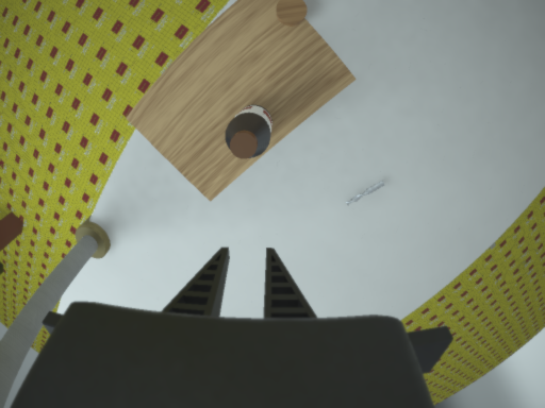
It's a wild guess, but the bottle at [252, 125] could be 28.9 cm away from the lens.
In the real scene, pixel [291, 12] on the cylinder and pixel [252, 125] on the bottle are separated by 19.3 cm, point to point.
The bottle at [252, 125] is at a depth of 32.1 cm.
